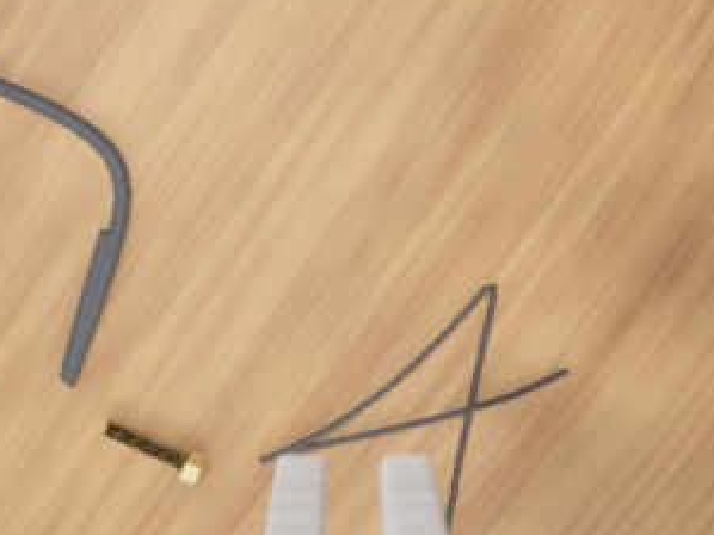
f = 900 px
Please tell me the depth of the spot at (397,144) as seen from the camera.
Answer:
~0.339 m
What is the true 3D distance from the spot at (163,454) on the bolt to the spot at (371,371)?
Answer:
~0.089 m
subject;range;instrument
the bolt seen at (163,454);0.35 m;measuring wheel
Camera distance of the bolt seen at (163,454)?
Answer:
0.35 m
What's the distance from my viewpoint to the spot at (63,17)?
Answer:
~0.324 m
